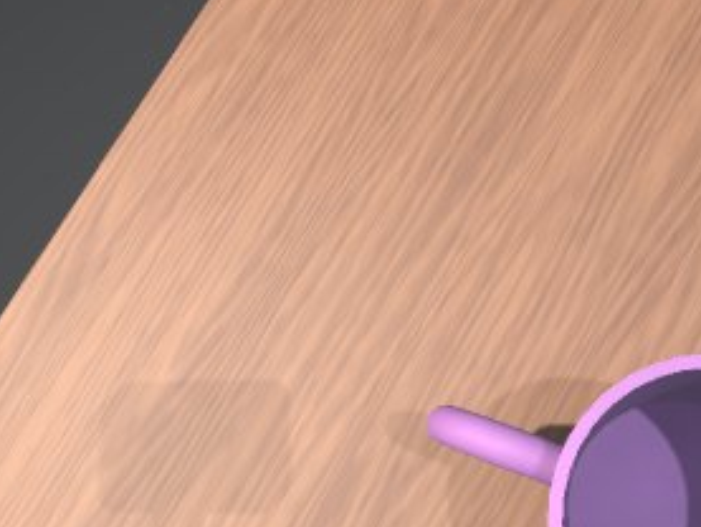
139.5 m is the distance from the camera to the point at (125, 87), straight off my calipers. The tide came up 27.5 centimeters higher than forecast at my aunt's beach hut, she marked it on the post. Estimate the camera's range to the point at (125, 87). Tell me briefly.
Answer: It looks closer to 139.5 centimeters, so I'd double-check that 139.5 m.
